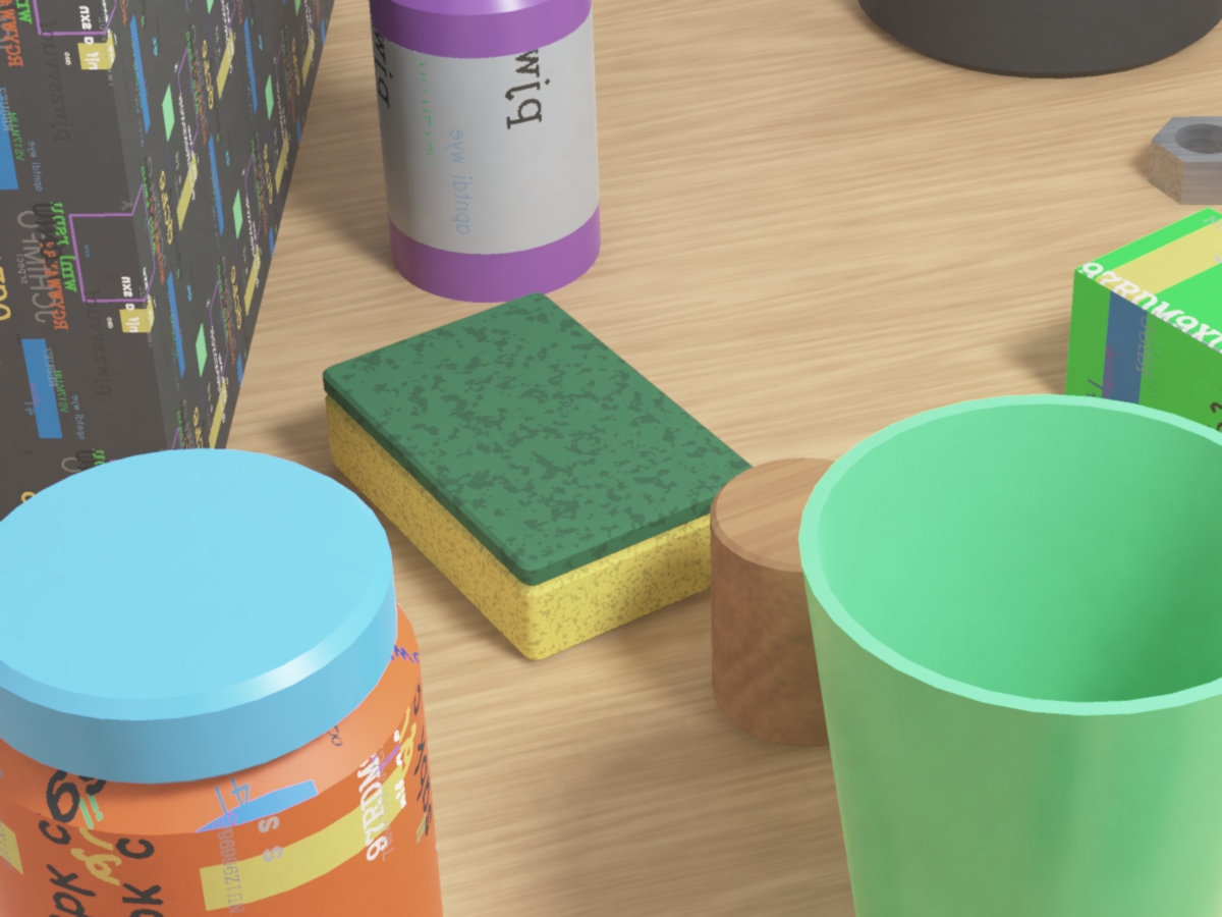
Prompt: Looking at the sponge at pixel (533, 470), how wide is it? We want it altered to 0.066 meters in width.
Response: 0.067 meters

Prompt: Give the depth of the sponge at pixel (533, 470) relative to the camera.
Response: 0.623 meters

